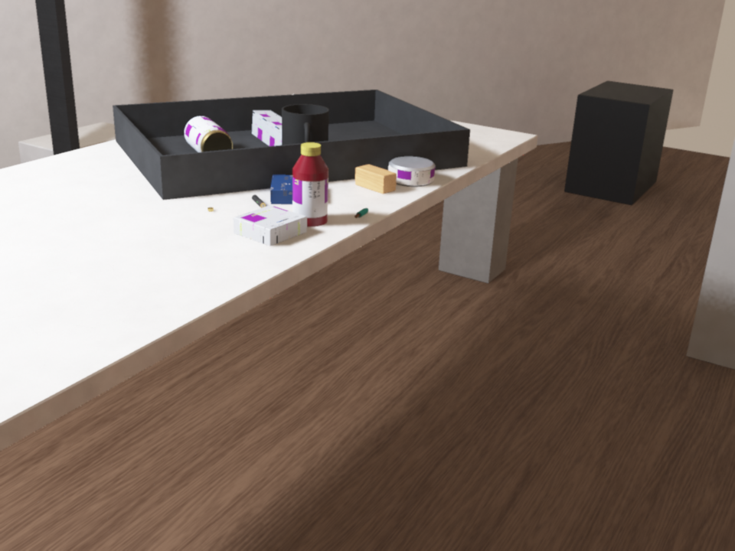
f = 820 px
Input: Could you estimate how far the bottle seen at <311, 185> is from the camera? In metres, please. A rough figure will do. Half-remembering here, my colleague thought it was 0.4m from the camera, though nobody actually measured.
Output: 1.3m
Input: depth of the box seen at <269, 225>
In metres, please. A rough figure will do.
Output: 1.2m
